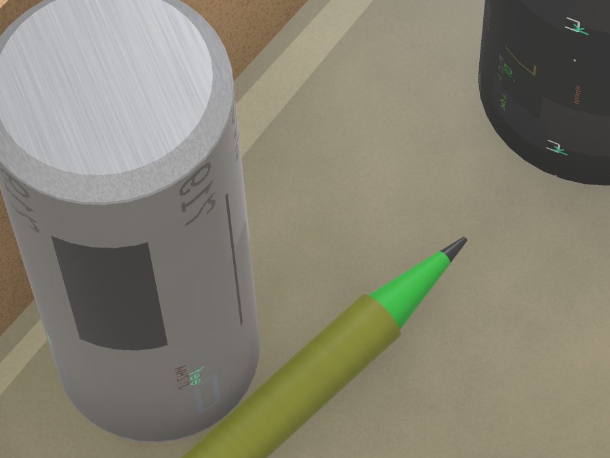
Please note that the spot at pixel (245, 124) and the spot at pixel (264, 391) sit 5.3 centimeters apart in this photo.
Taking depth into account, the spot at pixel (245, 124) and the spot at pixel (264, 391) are 5.3 centimeters apart.
